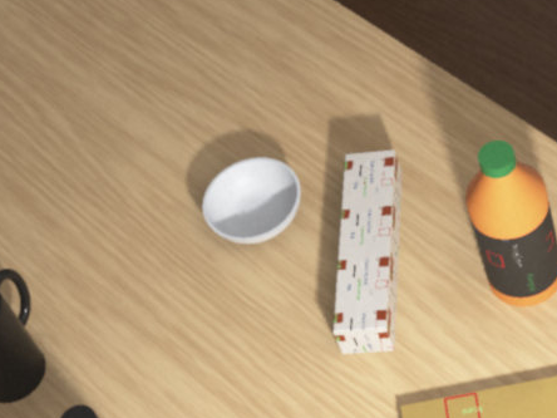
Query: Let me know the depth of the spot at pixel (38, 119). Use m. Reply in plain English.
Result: The distance between the lens and the spot at pixel (38, 119) is 1.81 m.
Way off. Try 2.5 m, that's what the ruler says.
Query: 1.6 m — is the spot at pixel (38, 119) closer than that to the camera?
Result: nope
